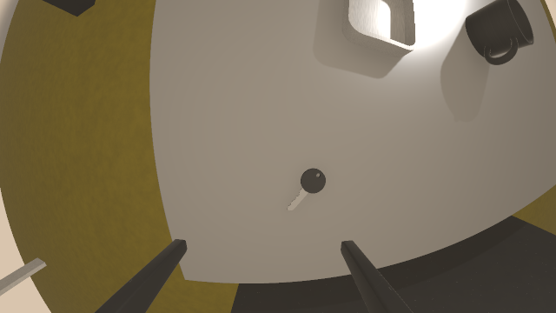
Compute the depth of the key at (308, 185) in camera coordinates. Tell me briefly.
Around 19.7 centimetres.
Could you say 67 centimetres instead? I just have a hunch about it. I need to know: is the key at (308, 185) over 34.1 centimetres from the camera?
No
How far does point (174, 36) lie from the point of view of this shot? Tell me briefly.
Somewhere near 18.5 centimetres.
